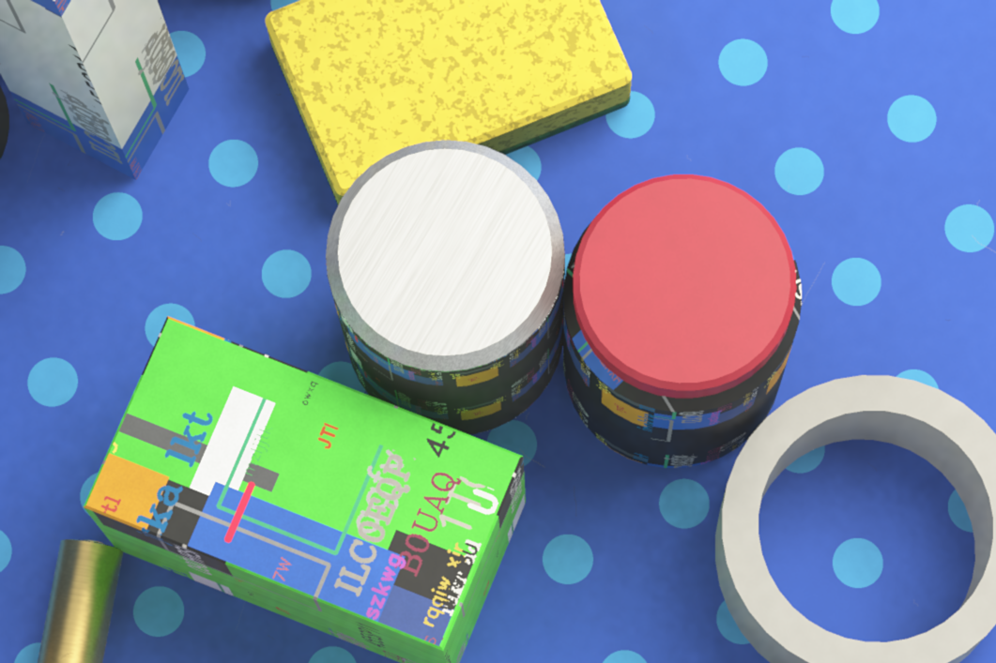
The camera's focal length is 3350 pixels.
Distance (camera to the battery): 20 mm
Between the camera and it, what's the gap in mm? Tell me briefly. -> Roughly 1096 mm. The 20 mm figure must have the wrong number or unit.
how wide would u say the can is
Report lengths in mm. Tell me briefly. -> 72 mm
